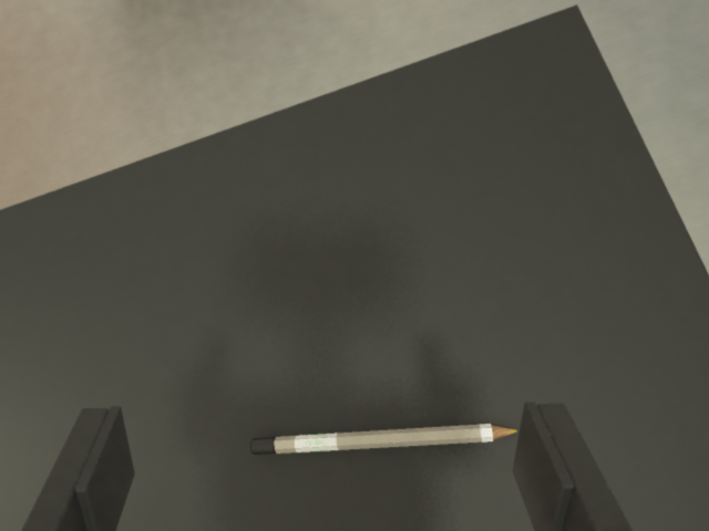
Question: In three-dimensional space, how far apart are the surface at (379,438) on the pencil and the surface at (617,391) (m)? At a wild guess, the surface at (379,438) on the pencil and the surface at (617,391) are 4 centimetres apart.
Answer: The Euclidean distance from the surface at (379,438) on the pencil to the surface at (617,391) measures 0.127 m.

